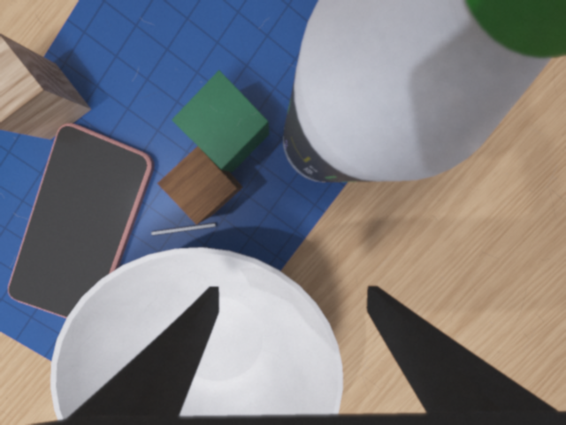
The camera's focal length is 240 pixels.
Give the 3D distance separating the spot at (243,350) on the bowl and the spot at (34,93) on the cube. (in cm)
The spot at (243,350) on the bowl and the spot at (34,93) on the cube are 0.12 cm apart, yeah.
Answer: 0.12 cm can't be right. It looks like about 22.3 cm.
